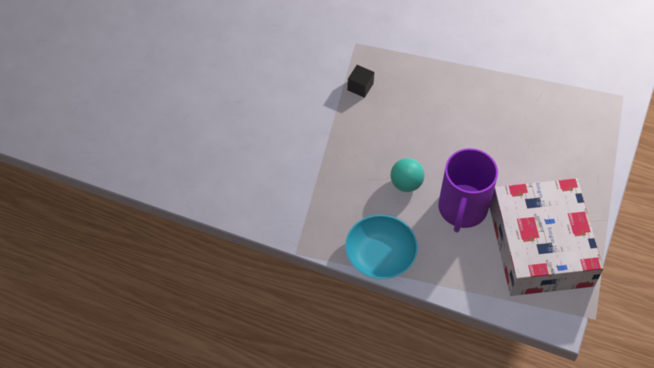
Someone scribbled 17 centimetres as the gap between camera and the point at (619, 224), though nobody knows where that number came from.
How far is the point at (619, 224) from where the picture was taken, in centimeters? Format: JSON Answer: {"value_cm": 271}
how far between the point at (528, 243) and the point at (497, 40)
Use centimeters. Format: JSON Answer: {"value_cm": 46}
